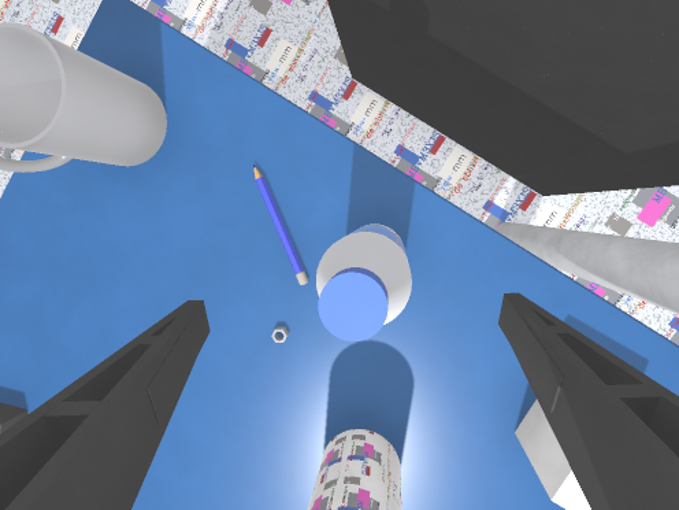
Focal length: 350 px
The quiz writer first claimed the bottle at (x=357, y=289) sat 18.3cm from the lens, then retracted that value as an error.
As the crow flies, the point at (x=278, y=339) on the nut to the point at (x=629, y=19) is 47.4cm.
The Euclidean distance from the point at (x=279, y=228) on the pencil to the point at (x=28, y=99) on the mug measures 22.4cm.
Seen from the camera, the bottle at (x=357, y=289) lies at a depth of 15.1cm.
